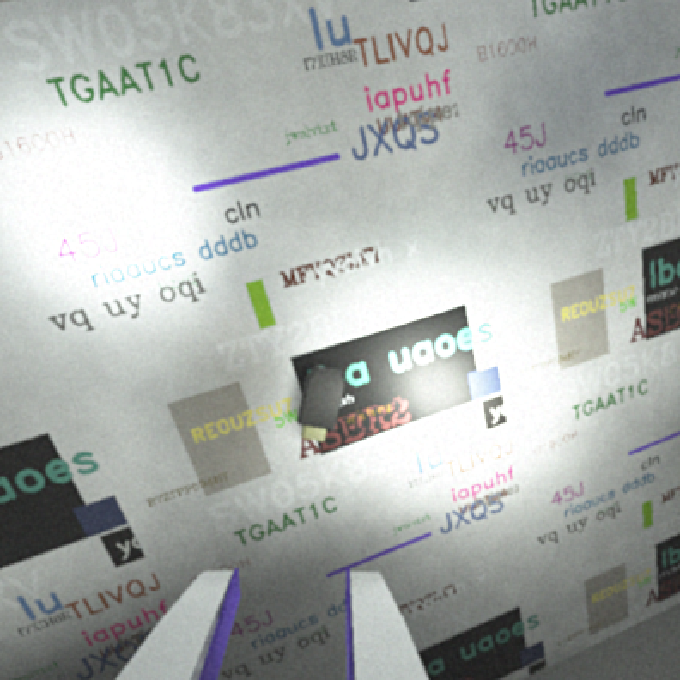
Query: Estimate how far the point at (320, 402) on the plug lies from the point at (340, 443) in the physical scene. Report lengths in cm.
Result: 3cm
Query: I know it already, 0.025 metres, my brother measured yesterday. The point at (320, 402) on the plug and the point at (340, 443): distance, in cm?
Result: 2.5cm
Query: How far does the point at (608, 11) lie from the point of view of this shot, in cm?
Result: 17.3cm
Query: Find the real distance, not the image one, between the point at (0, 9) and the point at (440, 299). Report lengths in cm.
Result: 17.4cm
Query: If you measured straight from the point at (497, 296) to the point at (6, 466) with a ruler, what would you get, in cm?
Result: 21.1cm
